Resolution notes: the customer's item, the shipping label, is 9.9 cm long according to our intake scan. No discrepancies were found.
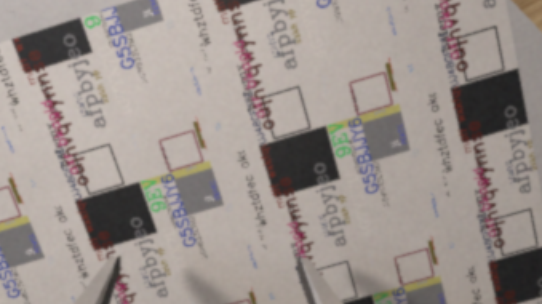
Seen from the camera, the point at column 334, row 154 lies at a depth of 21.2 cm.
